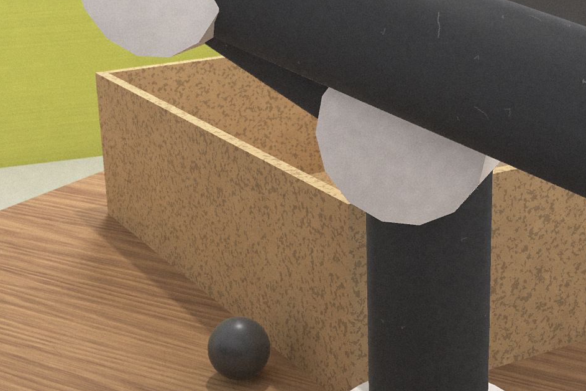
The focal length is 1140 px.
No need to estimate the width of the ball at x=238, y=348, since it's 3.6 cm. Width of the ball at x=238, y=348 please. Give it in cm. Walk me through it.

Physical size ≈ 3.6 cm, as given
So the width is 3.6 cm.
